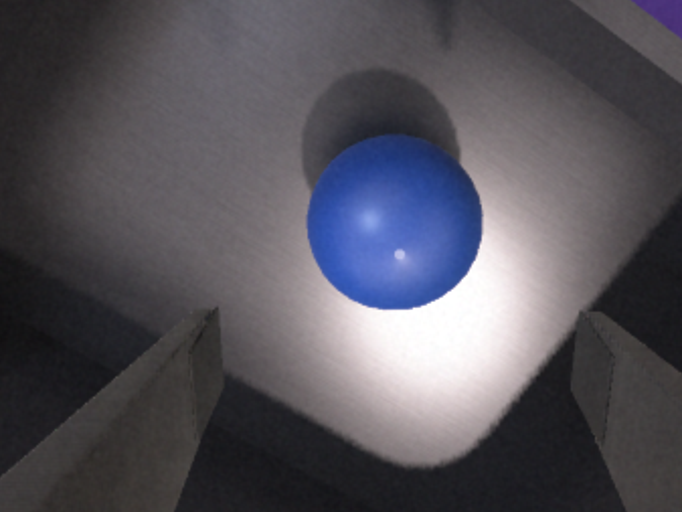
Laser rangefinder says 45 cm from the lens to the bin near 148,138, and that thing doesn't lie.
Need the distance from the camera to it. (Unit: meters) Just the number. 0.45
